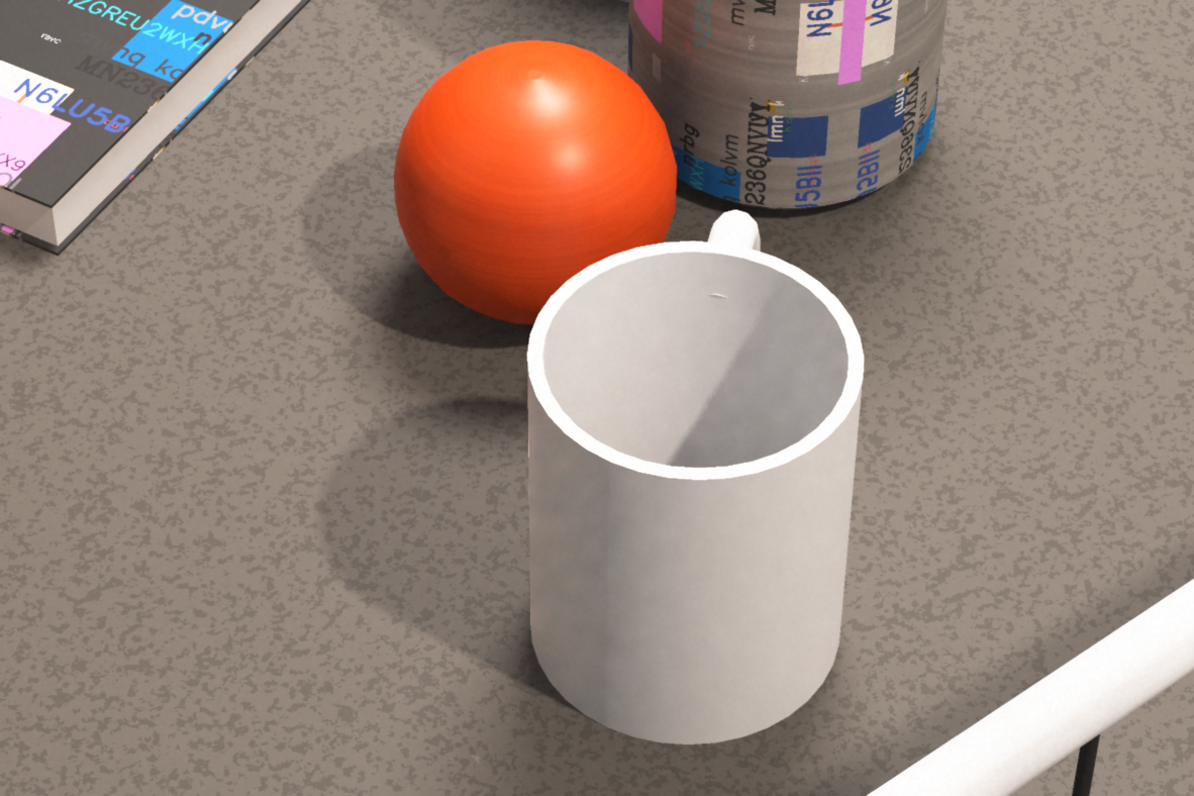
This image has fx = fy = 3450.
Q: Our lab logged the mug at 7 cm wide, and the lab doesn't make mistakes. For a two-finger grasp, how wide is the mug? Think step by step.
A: True size = 7.0 cm (your figure)
No estimate is needed, so the answer is 7.0 cm.
